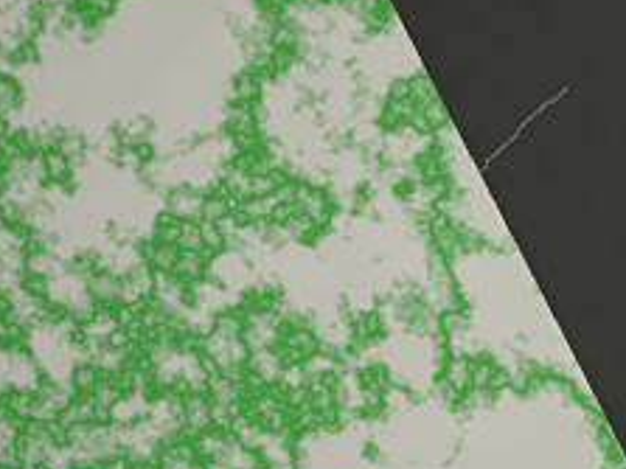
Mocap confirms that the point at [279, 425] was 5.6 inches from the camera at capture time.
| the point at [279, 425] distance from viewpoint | 5.6 inches. |
